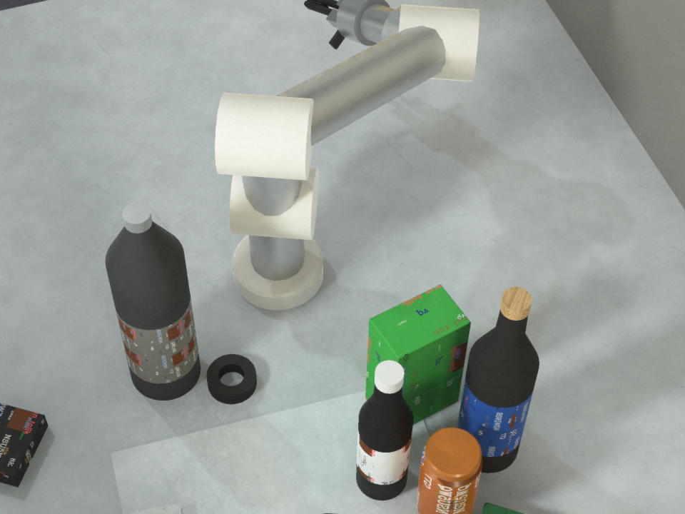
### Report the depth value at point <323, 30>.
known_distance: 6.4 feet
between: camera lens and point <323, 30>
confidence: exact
6.4 feet

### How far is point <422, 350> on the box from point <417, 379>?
~0.2 feet

